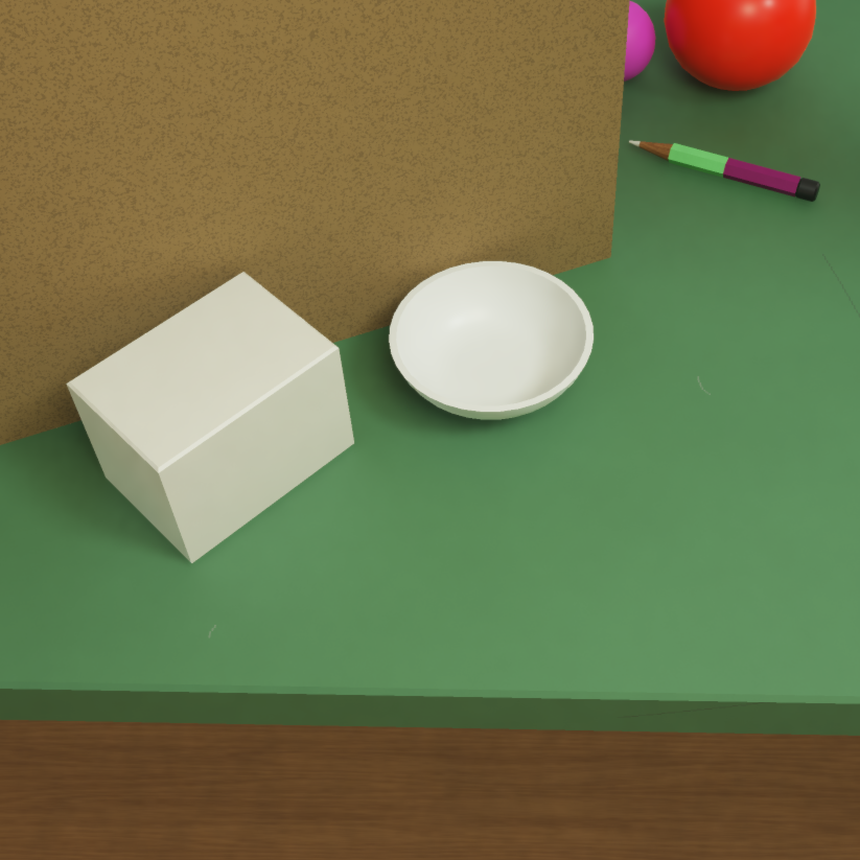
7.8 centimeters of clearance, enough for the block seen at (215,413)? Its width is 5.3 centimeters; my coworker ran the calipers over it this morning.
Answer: Yes
